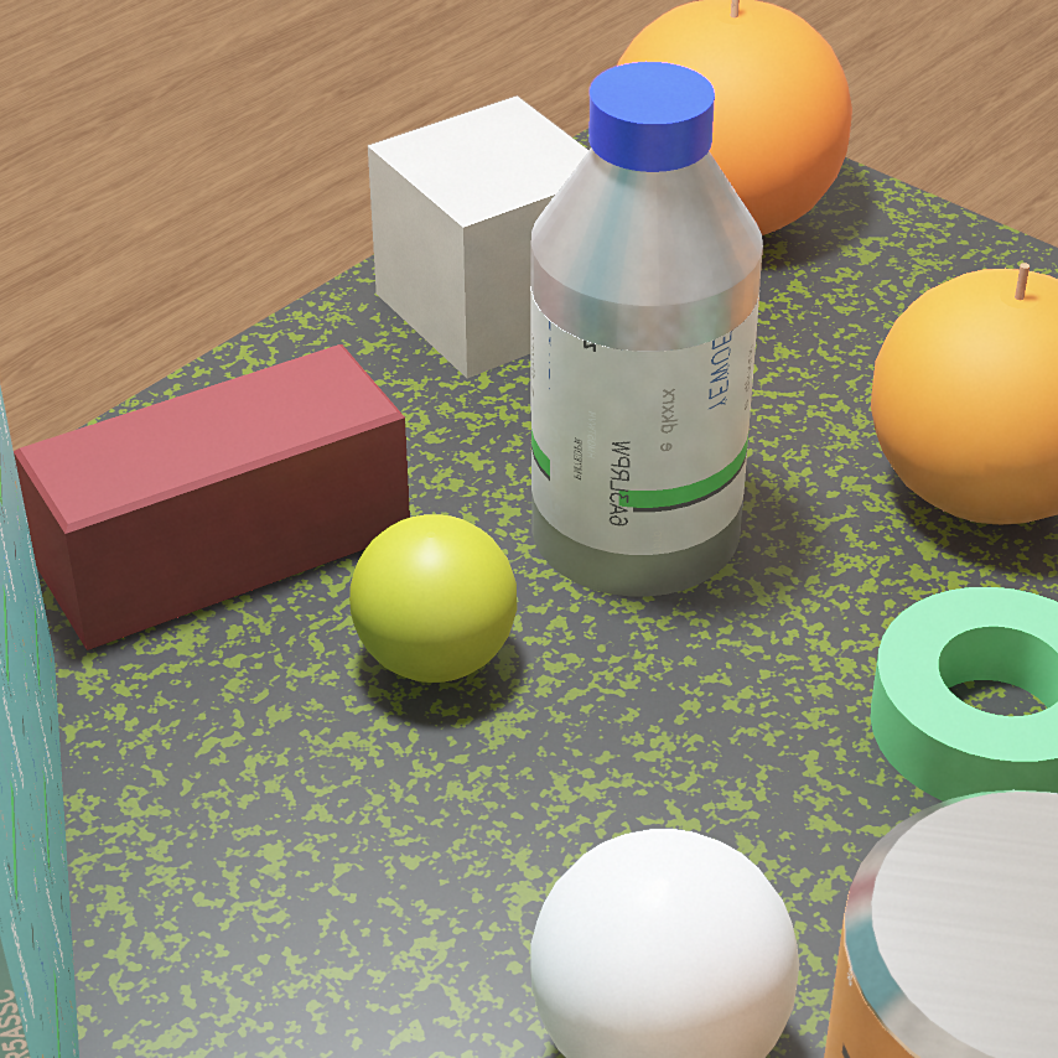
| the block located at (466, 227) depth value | 63.5 centimeters |
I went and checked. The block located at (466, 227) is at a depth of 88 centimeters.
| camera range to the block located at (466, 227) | 88 centimeters |
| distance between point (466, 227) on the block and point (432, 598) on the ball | 19.4 centimeters |
